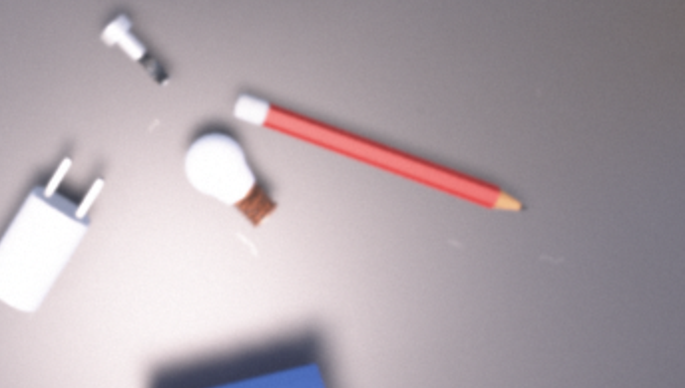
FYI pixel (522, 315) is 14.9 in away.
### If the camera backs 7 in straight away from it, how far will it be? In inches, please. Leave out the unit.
21.9

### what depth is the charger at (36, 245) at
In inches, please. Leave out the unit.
12.8

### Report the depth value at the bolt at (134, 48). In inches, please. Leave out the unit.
13.1

